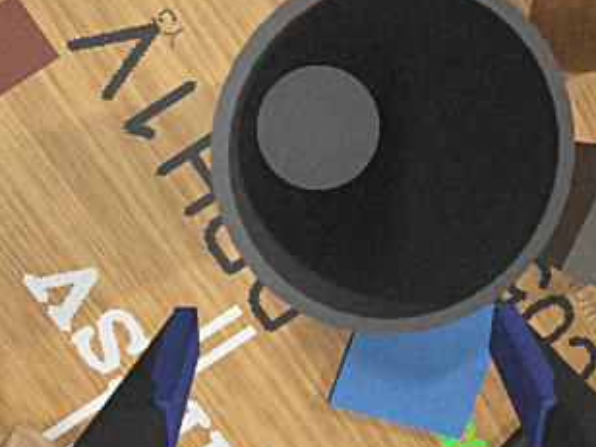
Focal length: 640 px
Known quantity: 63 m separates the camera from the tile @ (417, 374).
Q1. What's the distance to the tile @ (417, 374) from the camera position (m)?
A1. It looks closer to 0.225 m, so I'd double-check that 63 m.

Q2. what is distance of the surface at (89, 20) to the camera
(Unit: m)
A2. 0.193 m

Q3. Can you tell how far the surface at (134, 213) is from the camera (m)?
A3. 0.207 m

